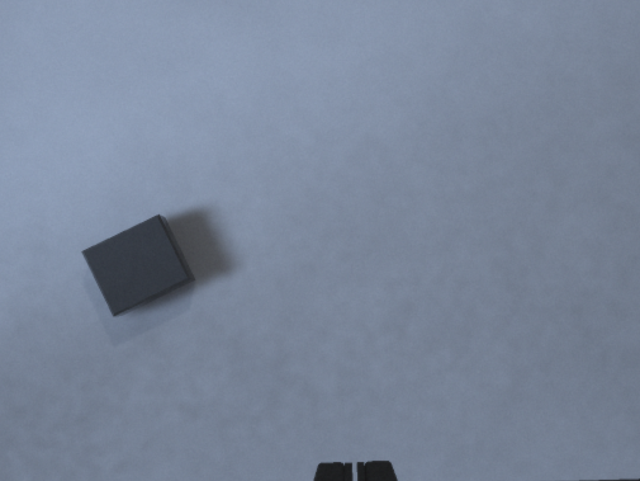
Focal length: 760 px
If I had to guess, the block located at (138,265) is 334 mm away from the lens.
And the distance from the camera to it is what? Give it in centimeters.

32.4 cm.

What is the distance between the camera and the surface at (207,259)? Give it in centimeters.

34 cm.

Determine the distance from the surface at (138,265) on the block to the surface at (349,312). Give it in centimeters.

9.4 cm.

